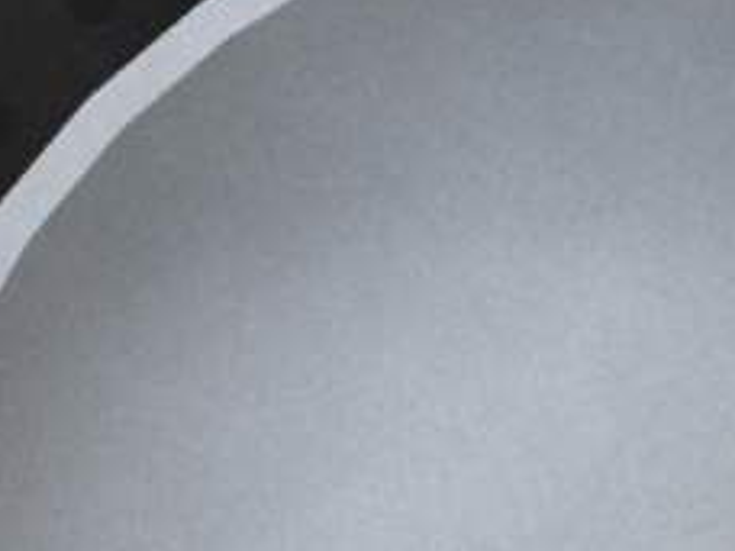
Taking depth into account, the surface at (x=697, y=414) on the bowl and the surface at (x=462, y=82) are 1.2 inches apart.
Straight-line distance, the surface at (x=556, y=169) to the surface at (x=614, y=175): 0.2 inches.
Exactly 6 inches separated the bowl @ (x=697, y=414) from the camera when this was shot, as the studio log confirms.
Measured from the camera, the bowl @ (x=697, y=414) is 6 inches away.
